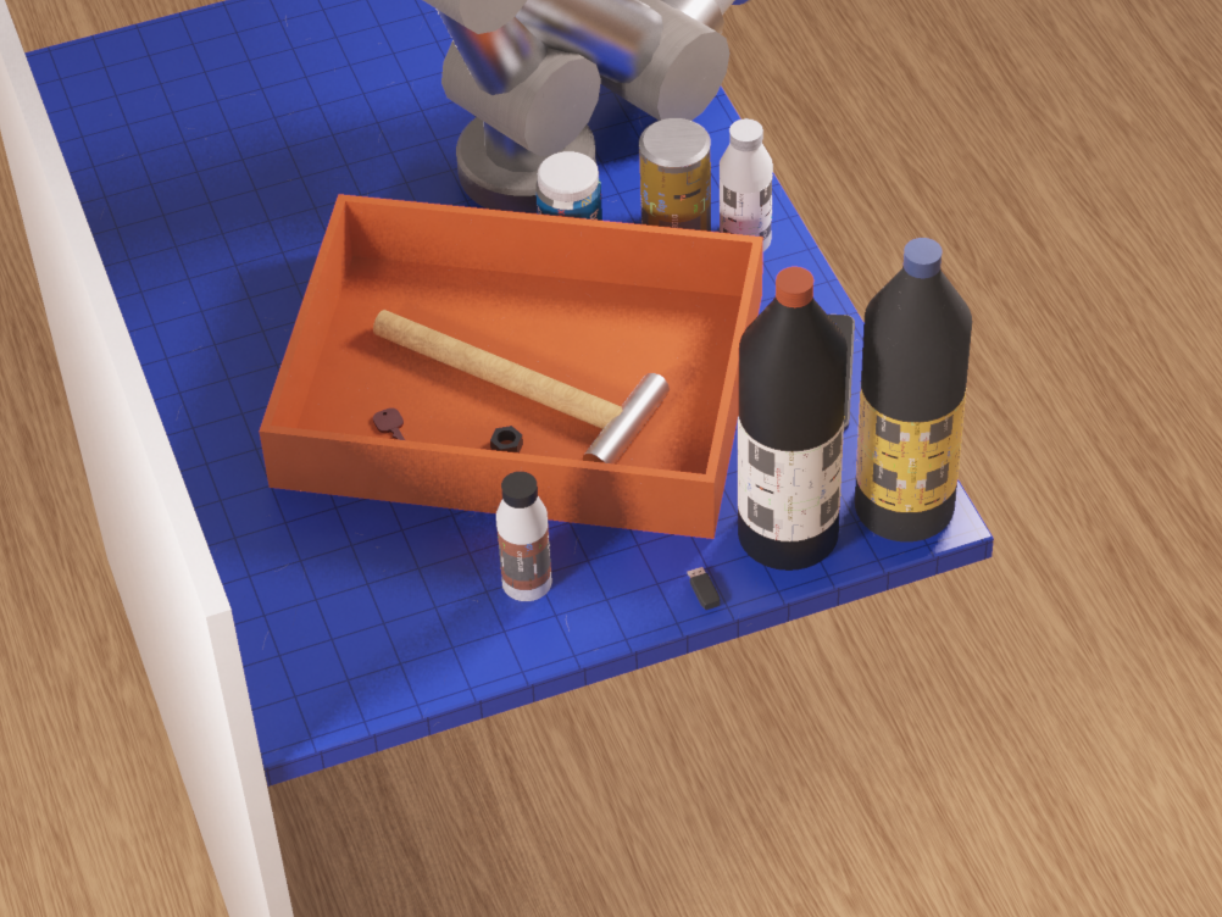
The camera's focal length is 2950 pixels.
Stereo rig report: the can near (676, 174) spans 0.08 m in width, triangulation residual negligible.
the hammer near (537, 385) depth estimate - 3.32 m
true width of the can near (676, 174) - 0.08 m
